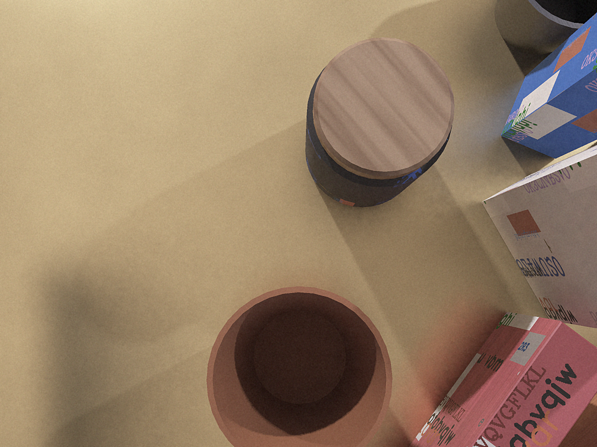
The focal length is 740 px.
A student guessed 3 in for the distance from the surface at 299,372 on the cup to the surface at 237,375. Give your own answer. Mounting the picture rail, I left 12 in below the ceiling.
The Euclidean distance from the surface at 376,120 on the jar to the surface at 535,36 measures 6 in.
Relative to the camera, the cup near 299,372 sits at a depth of 18.3 in.
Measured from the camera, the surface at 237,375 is 16.5 in away.
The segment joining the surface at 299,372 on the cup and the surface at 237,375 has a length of 2.3 in.
